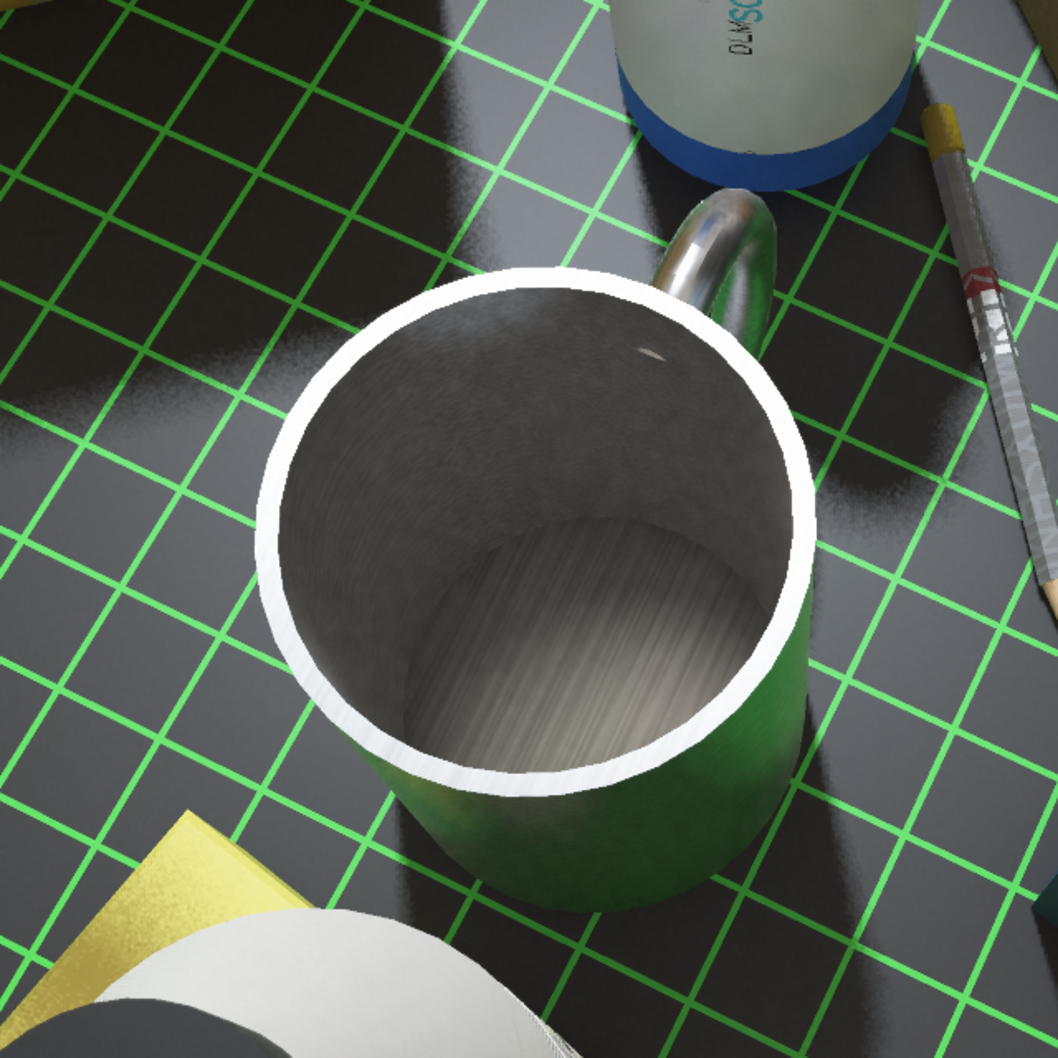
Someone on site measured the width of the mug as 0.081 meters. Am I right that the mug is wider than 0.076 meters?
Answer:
yes
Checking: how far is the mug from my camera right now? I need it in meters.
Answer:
around 0.414 meters
